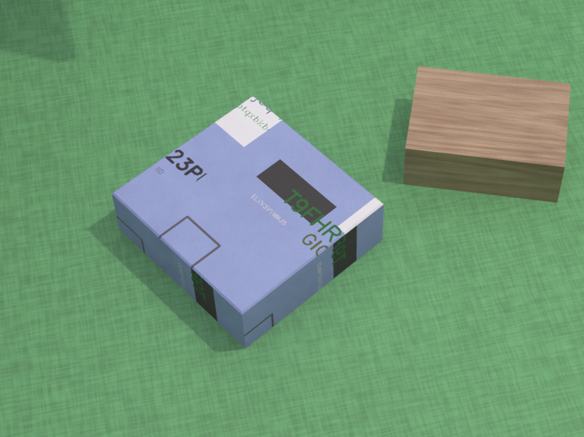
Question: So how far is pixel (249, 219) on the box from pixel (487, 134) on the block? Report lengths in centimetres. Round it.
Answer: 12 cm

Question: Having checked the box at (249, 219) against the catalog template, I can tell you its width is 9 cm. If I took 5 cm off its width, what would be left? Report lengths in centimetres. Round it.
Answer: 4 cm

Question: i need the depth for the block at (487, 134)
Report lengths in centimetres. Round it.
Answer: 65 cm

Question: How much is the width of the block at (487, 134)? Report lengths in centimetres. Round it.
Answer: 7 cm

